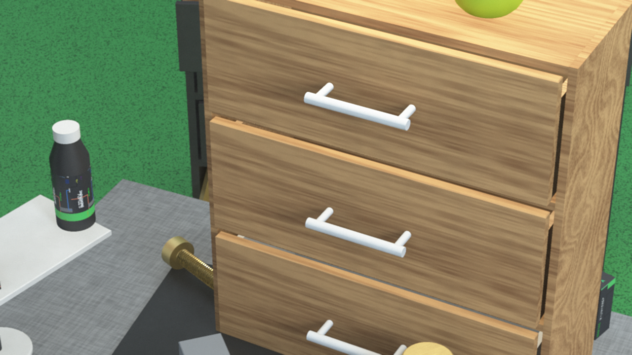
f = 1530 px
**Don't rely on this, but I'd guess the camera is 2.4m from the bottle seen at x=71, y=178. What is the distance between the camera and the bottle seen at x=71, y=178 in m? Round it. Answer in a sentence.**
It's 1.7m away.

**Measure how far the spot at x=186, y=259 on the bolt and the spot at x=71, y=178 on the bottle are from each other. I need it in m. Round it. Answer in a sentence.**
The distance is about 0.2m.

